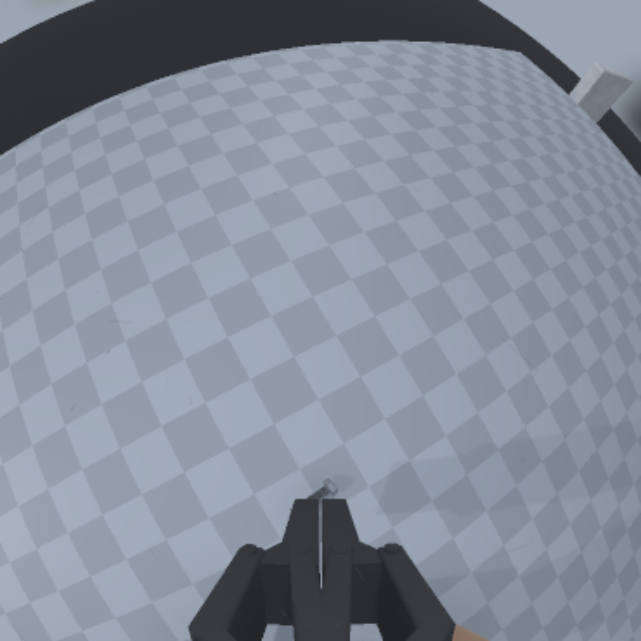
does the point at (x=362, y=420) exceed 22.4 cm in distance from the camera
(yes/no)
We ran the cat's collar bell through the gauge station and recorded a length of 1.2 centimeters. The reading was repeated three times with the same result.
No
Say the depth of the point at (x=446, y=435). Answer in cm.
19 cm
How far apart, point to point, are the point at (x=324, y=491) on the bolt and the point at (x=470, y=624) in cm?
12.5 cm
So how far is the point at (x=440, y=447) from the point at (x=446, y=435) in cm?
0.8 cm
